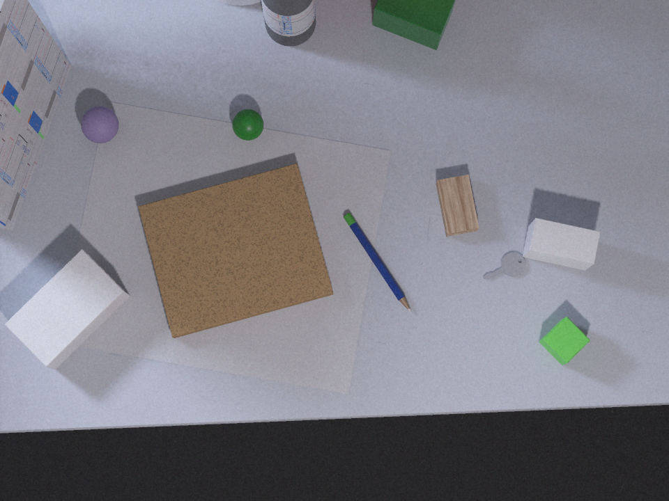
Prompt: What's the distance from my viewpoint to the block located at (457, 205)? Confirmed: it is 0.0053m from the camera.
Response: It looks closer to 1.59m, so I'd double-check that 0.0053m.

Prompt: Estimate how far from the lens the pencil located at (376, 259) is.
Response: 1.59m

